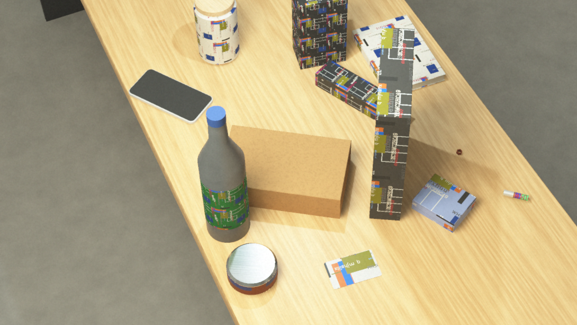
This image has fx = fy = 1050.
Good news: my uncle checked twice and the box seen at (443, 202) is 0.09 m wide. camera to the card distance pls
1.75 m.

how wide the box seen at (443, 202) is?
0.09 m.

